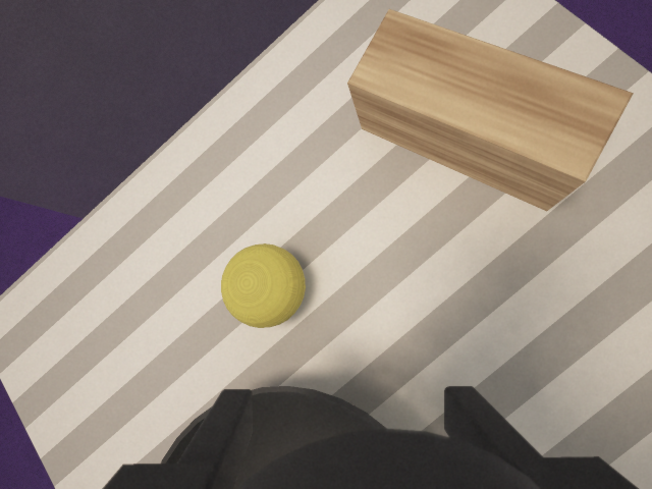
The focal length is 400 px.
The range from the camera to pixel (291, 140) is 318 millimeters.
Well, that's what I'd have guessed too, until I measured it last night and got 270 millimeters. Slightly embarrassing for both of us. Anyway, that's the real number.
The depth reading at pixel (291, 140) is 270 millimeters.
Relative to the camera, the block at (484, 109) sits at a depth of 188 millimeters.
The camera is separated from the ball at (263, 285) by 209 millimeters.
